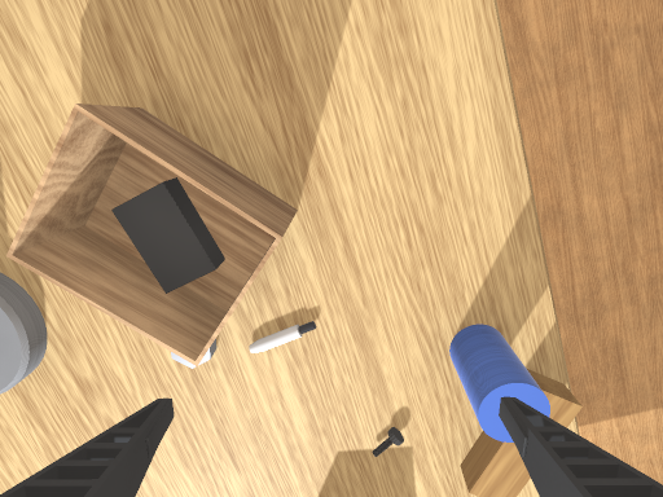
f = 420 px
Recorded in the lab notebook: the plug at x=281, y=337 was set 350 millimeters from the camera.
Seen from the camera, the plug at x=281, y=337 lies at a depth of 350 millimeters.
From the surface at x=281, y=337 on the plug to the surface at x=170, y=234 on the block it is 121 millimeters.
